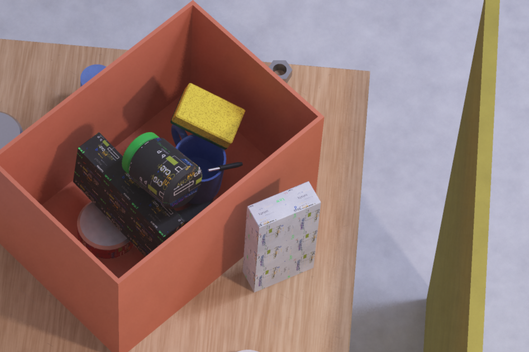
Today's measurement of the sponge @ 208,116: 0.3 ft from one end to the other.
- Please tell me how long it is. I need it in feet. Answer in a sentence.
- The span of the sponge @ 208,116 along its longest direction is 0.3 ft.
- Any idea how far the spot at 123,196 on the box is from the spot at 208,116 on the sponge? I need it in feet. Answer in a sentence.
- The straight-line distance between the spot at 123,196 on the box and the spot at 208,116 on the sponge is 0.6 ft.
